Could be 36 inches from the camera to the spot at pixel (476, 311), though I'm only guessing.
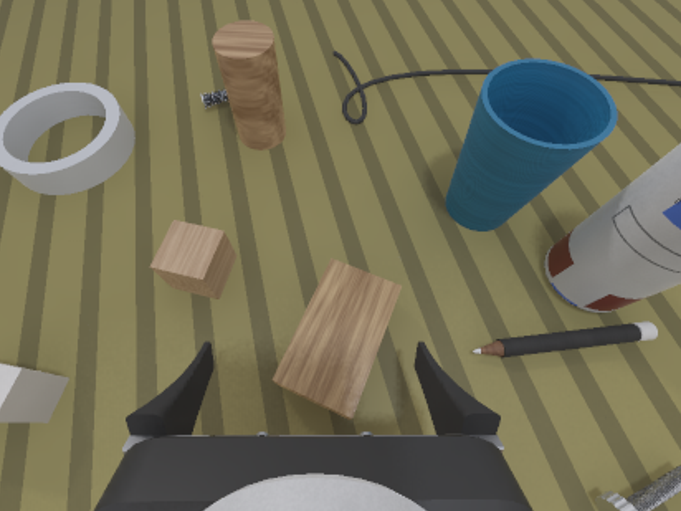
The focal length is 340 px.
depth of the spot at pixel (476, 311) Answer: ~8.8 inches.
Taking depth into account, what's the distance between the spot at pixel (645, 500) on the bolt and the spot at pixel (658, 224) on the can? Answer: ~5.2 inches.
